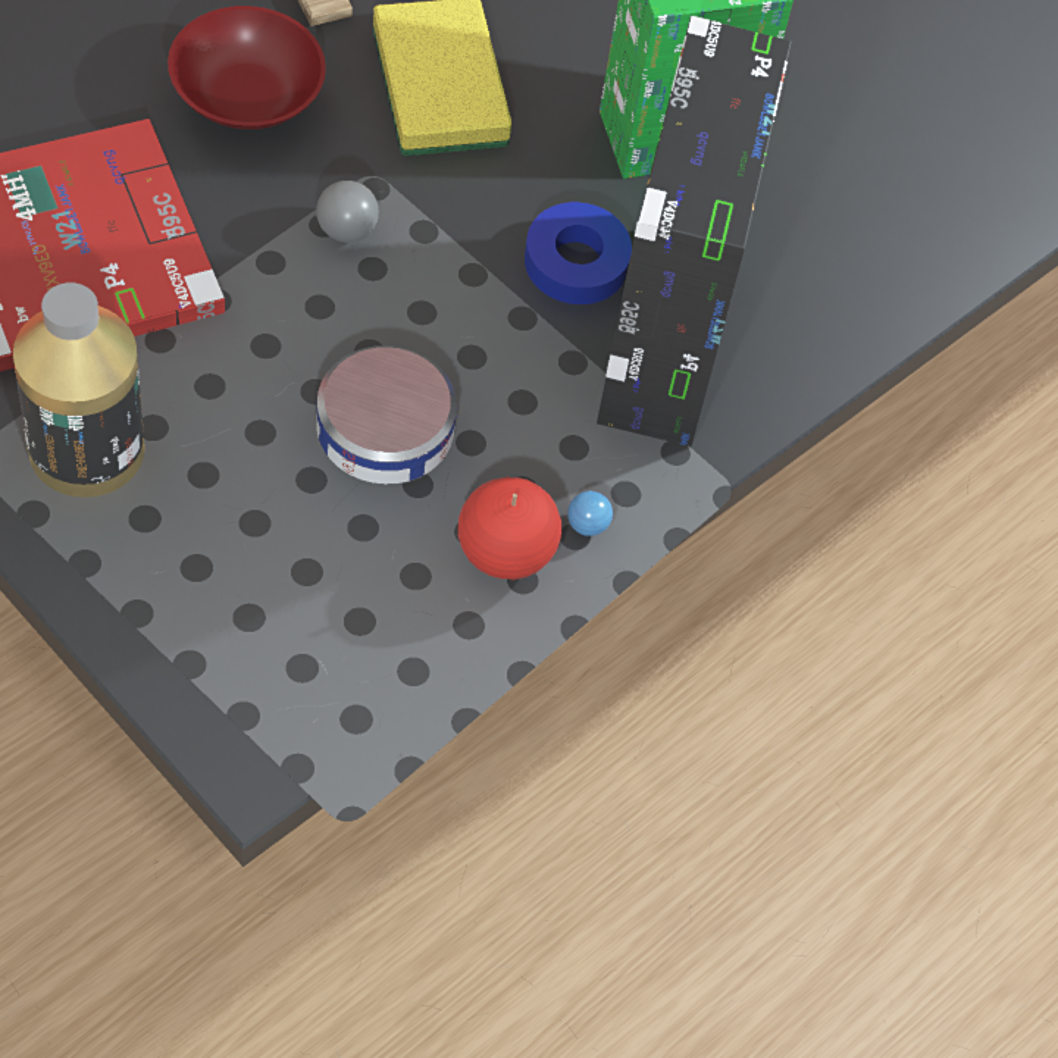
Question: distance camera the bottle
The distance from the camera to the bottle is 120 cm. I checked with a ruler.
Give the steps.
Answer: Depth = 120.0 cm, as given
So the depth is 120.0 cm.
